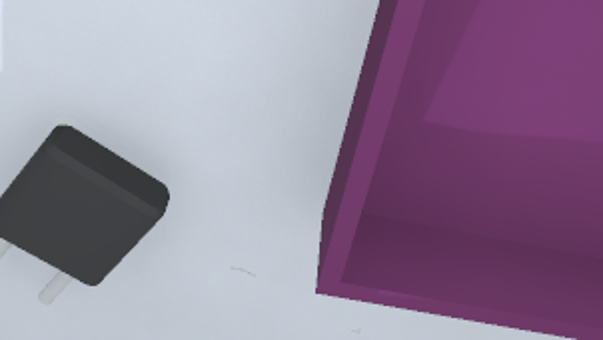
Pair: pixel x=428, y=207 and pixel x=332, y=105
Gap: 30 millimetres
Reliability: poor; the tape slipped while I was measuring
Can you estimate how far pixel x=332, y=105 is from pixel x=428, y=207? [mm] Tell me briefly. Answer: approx 40 millimetres
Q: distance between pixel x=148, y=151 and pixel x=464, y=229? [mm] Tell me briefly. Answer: It comes to 87 millimetres.
